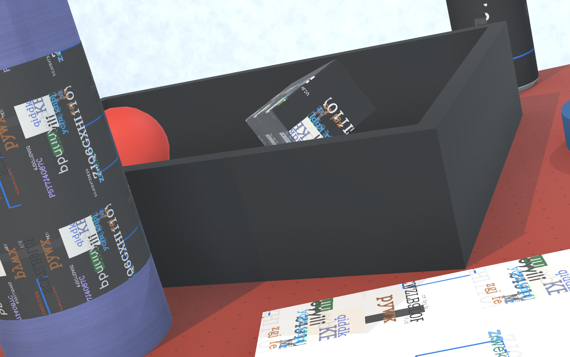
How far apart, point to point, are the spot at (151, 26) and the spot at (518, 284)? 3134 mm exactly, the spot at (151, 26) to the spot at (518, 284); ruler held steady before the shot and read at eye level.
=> 3134 mm
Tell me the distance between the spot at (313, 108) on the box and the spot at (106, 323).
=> roughly 170 mm
